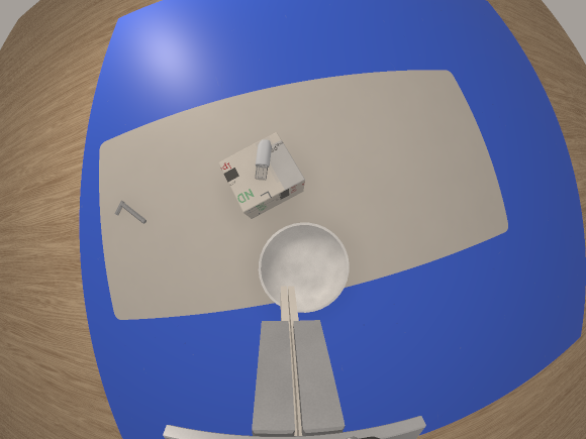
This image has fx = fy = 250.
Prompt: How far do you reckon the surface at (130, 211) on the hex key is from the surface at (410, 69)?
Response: 51.9 centimeters

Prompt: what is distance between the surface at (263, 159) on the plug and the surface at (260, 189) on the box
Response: 3.2 centimeters

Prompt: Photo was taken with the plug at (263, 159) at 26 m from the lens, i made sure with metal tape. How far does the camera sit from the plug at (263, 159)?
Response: I think there's been a mix-up: it looks like 26.5 centimeters, not 26 m.

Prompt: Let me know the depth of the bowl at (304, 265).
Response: 31.8 centimeters

